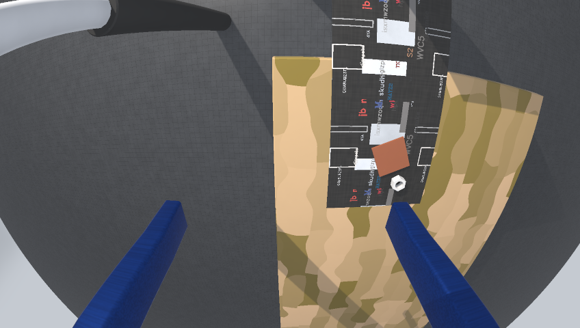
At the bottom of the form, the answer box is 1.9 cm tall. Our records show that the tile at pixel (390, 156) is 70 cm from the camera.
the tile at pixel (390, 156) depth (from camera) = 70 cm
